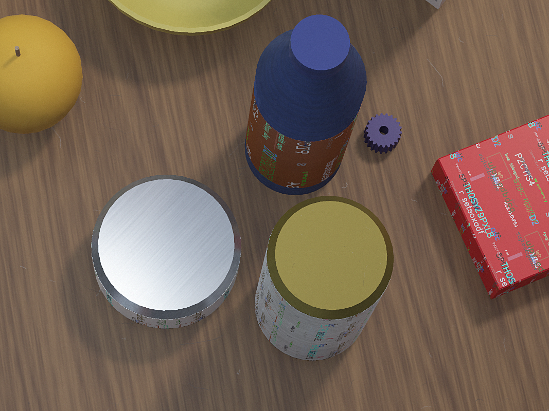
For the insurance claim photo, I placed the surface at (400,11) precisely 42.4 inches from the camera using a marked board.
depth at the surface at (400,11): 42.4 inches
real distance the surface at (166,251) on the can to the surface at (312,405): 5.1 inches
